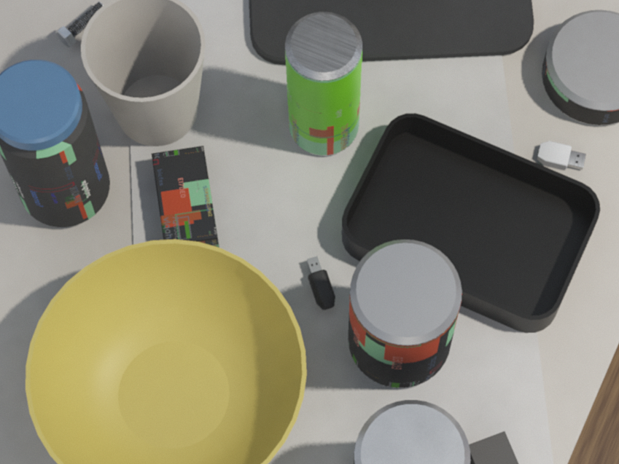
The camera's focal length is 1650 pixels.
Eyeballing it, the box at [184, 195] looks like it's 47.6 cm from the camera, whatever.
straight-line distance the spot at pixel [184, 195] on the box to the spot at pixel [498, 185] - 23.3 cm
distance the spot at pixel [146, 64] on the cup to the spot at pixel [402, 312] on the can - 30.8 cm
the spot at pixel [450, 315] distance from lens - 108.3 cm
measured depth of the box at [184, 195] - 121.1 cm
